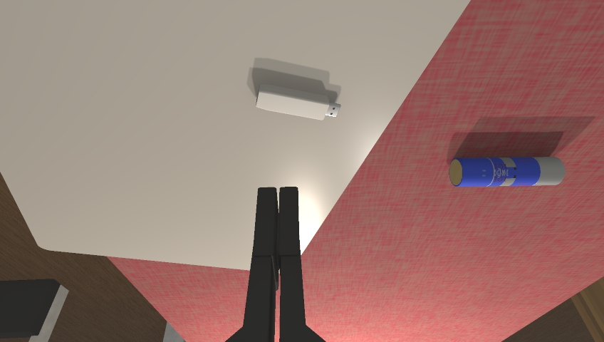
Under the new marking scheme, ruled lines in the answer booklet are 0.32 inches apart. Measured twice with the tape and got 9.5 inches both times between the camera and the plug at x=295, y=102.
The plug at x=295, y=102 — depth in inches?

9.5

